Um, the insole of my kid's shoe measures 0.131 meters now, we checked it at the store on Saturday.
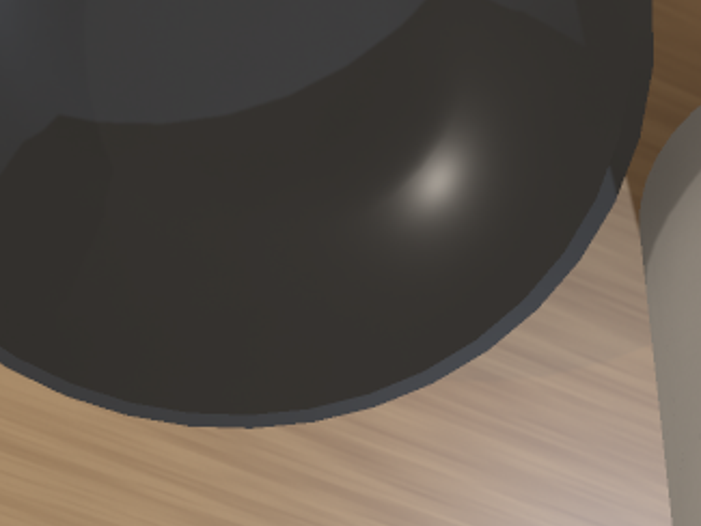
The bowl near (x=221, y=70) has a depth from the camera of 0.224 meters.
